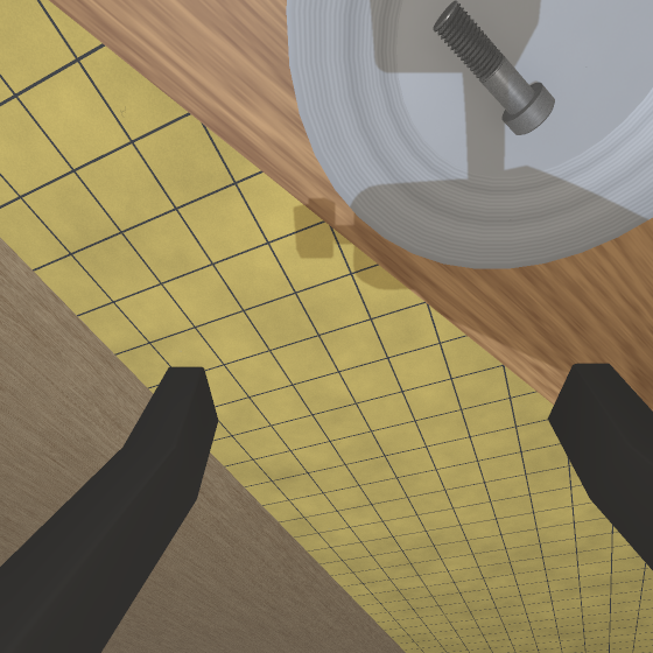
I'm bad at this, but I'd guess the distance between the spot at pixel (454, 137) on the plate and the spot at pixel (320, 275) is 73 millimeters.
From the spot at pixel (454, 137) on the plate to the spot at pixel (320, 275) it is 101 millimeters.
